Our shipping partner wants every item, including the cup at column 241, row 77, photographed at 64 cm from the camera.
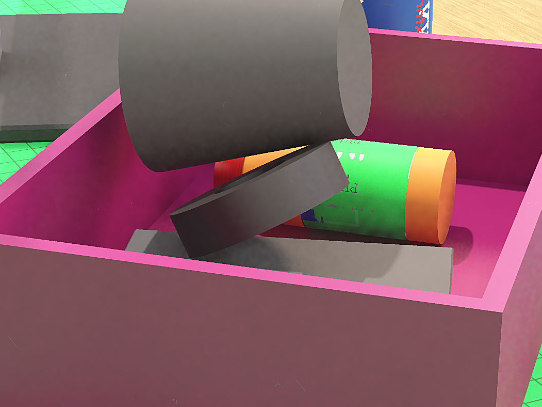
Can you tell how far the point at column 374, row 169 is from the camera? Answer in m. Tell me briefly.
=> About 0.729 metres.
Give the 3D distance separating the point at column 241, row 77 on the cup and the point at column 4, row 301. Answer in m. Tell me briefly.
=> About 0.14 metres.
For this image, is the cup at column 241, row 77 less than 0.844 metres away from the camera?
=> yes
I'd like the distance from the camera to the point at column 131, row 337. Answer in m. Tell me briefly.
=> About 0.563 metres.
